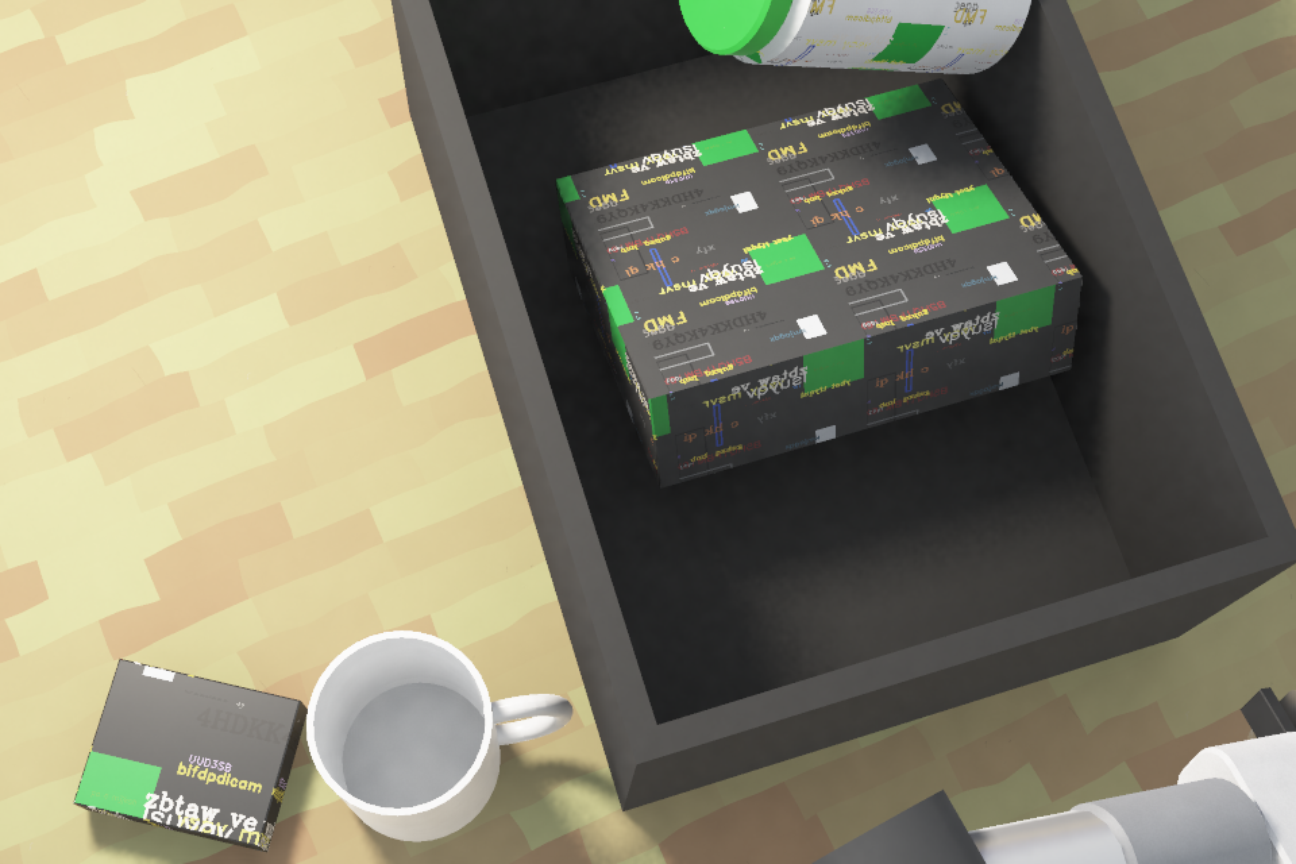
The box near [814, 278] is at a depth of 868mm.
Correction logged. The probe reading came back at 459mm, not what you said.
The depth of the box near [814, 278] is 459mm.
